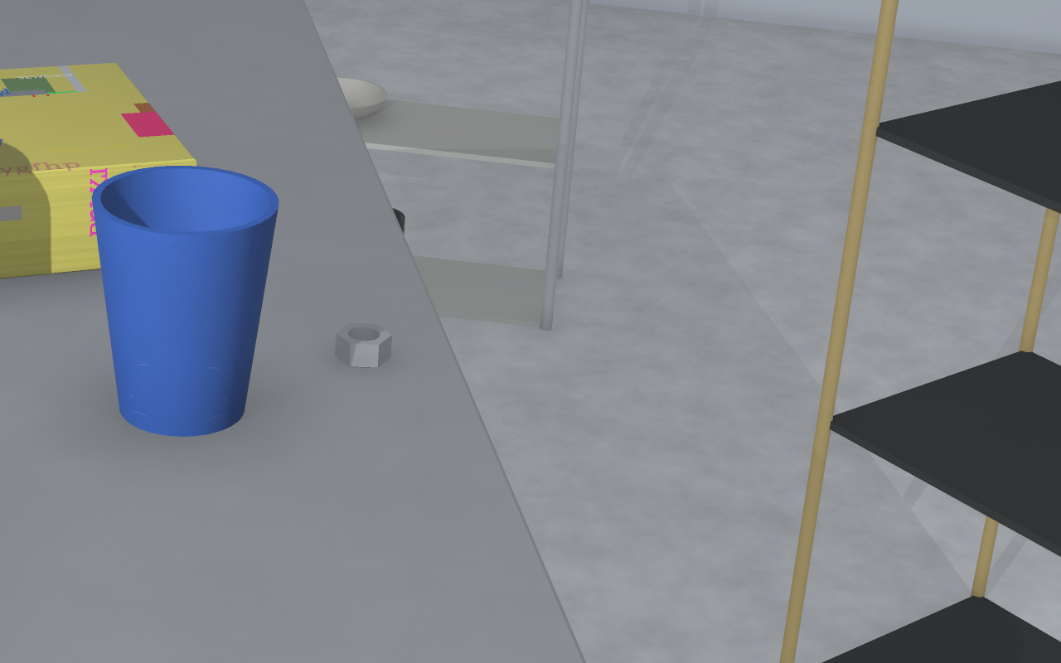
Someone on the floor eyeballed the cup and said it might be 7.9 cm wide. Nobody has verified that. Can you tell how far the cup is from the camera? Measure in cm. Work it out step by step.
Physical span: about 5.5 cm
Edge pixels: (105, 301), (262, 301)
Apparent span = 262 - 105 = 157 px
Focal length: about 2210 px
Depth = focal length * physical span / apparent span = 2210 * 5.5 / 157 = 77.4 cm
